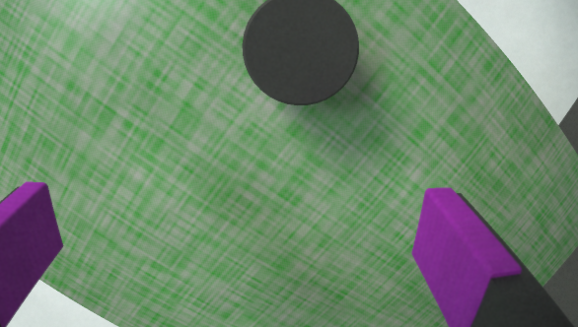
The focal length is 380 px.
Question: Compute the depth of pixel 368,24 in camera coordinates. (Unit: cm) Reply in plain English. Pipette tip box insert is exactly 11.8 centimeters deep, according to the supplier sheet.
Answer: 18.6 centimeters, roughly.

